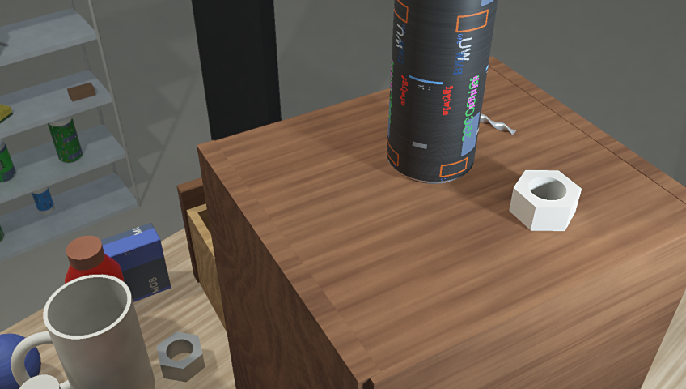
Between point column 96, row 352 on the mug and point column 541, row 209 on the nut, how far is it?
367 mm.
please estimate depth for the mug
556 mm.
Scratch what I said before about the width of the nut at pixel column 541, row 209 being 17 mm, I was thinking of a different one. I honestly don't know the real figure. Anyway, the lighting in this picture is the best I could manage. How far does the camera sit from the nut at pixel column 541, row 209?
377 mm.
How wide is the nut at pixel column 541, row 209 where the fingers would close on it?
34 mm.
